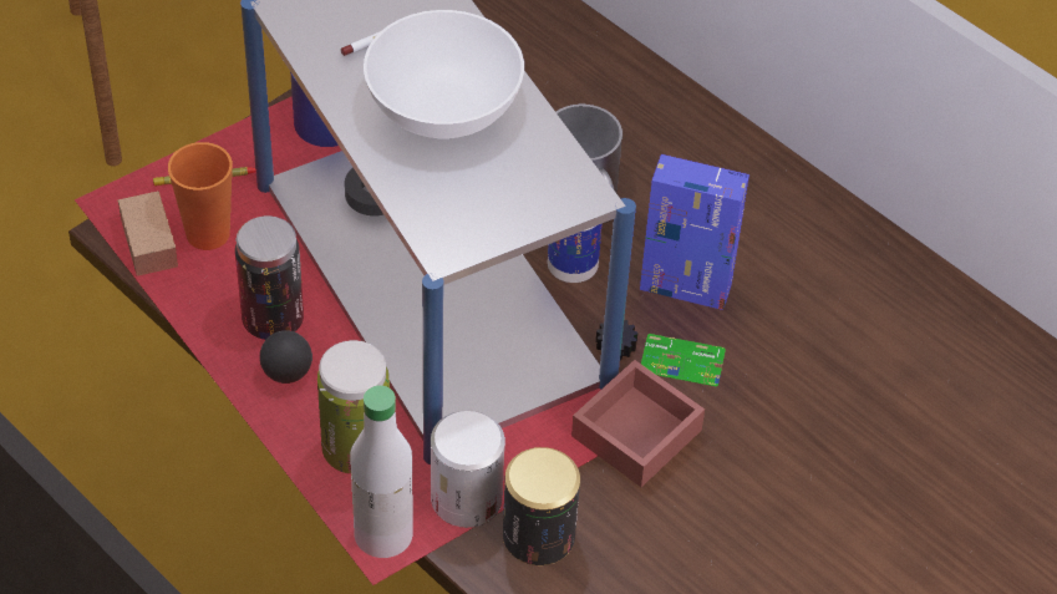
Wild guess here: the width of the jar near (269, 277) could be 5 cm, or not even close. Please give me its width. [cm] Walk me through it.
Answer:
Distance from the camera ≈ 239.1 cm
Edge pixels: (238, 280), (300, 274)
Size in the image = sqrt((300 - 238)^2 + (280 - 274)^2) = 62 px
Focal length ≈ 2250 px
Physical size = distance from the camera * size in the image / focal length = 239.1 * 62 / 2250 = 6.6 cm
